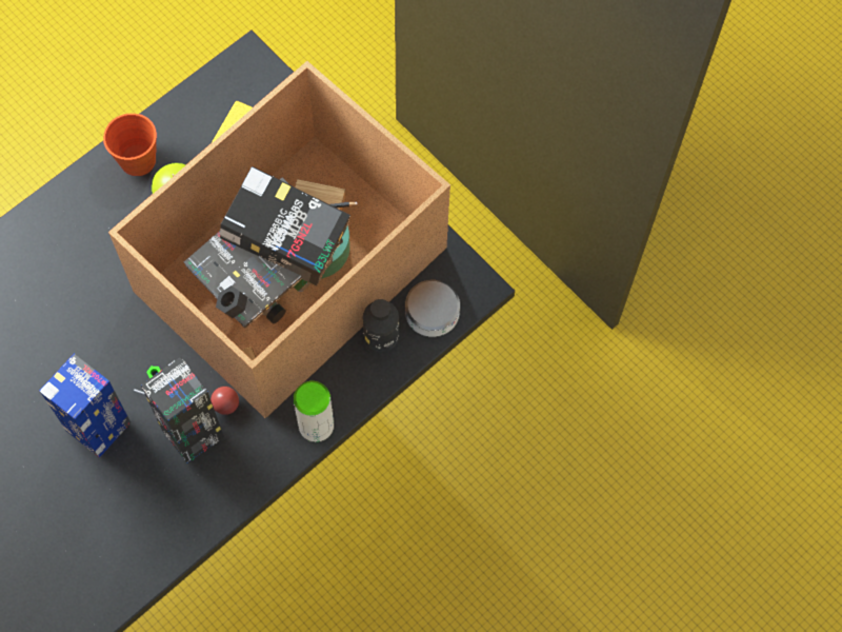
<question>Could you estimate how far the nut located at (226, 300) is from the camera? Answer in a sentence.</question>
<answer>The camera depth at the nut located at (226, 300) is 2.24 metres.</answer>
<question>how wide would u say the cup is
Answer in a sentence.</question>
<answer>Measured across, the cup comes to 0.09 metres.</answer>
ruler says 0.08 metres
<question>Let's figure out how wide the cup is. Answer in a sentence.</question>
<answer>Edge to edge, the cup spans 0.08 metres.</answer>
